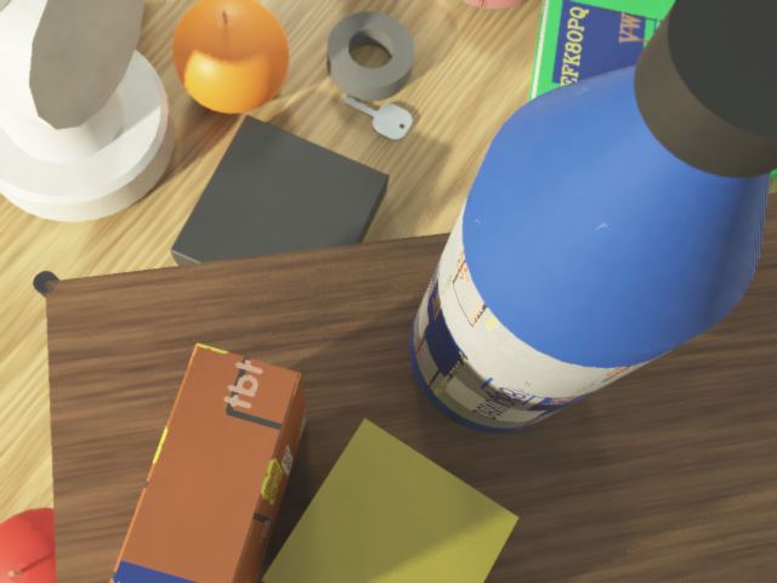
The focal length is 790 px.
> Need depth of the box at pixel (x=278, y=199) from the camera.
Roughly 498 millimetres
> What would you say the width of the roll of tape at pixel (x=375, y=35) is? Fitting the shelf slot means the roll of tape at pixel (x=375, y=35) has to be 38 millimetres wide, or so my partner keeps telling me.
Roughly 60 millimetres
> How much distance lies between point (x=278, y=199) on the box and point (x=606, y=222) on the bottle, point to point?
Roughly 375 millimetres
